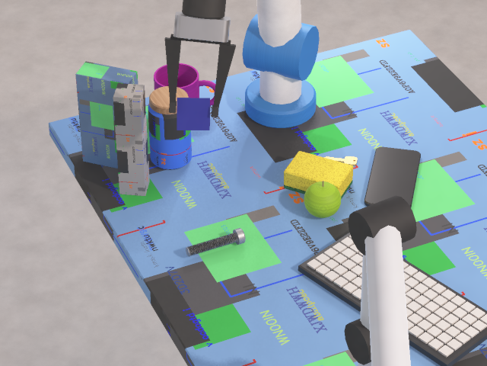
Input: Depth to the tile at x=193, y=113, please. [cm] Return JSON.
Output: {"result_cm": 237}
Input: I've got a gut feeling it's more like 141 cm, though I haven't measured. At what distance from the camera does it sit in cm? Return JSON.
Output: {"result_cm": 237}
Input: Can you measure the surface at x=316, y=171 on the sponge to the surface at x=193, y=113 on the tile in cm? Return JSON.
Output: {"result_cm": 29}
